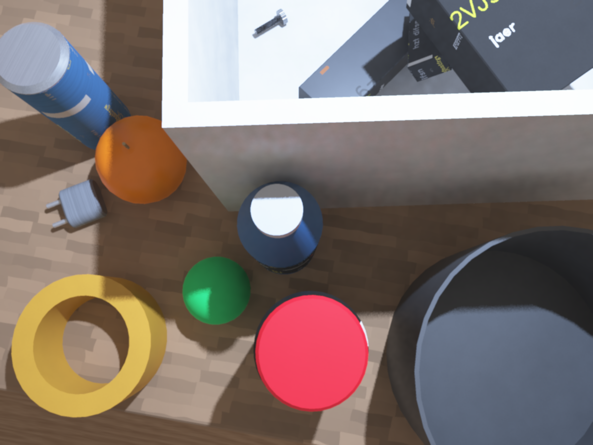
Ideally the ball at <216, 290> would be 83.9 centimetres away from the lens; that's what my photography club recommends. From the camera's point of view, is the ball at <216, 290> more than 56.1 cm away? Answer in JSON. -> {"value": false}
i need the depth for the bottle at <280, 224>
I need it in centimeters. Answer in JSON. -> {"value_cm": 27.3}
